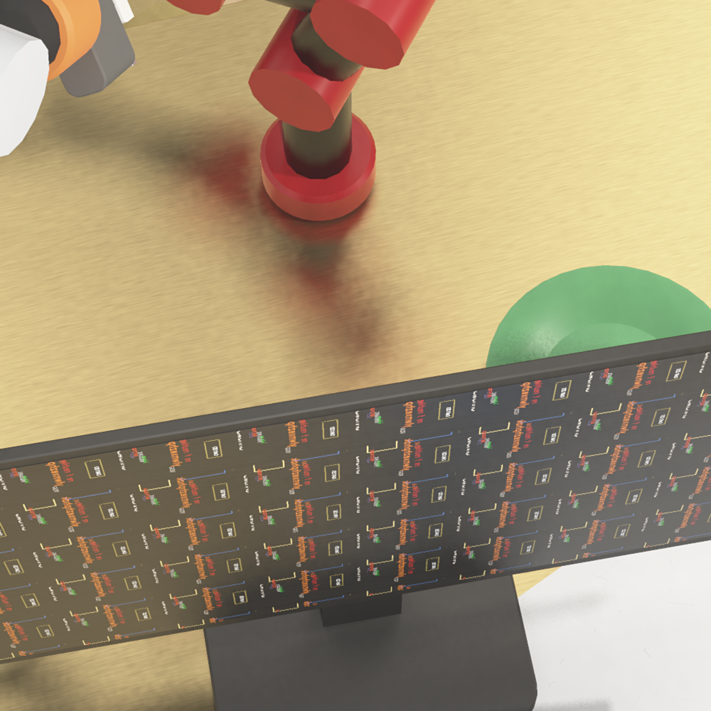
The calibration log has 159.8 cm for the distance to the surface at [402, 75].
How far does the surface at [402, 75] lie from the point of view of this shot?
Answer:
159.8 cm
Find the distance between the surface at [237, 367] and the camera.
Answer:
149.1 cm
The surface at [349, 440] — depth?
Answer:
107.2 cm
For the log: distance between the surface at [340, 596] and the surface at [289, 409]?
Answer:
31.1 cm
